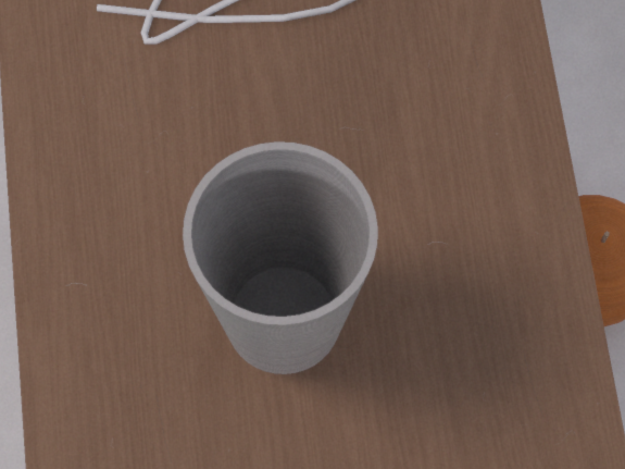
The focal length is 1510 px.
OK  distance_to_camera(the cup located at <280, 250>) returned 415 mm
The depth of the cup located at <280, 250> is 415 mm.
